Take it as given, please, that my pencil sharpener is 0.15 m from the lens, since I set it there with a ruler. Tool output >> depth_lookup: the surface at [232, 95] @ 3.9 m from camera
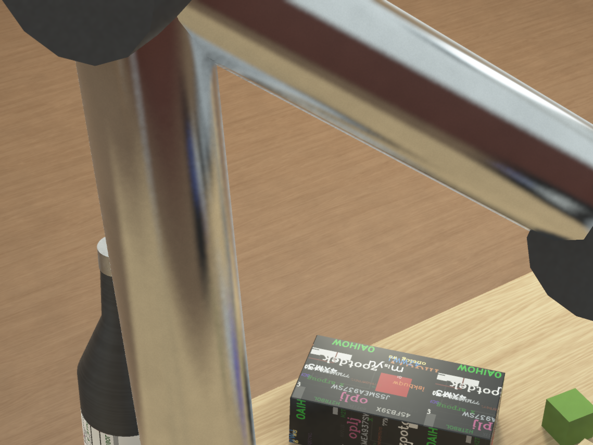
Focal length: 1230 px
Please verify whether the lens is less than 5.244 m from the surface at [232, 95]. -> yep
